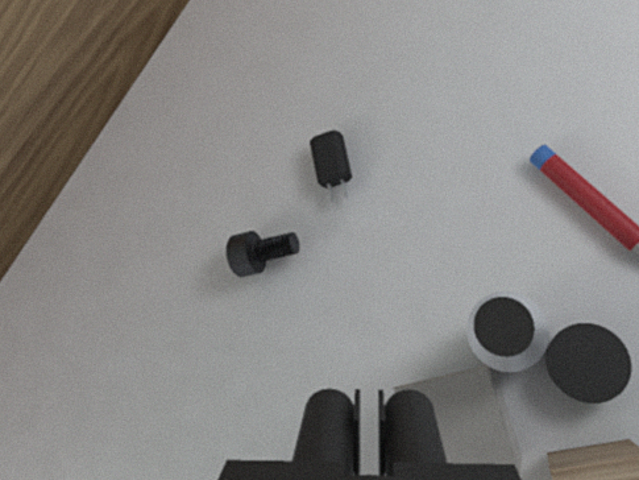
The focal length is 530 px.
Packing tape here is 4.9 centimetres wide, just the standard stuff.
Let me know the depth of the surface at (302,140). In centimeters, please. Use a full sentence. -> The distance from the camera to the surface at (302,140) is 49.2 centimetres.
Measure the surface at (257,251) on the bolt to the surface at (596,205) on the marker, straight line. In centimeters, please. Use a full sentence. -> The distance from the surface at (257,251) on the bolt to the surface at (596,205) on the marker is 26.9 centimetres.
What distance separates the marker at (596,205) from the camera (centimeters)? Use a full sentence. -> The z-distance from the camera to the marker at (596,205) is 36.9 centimetres.
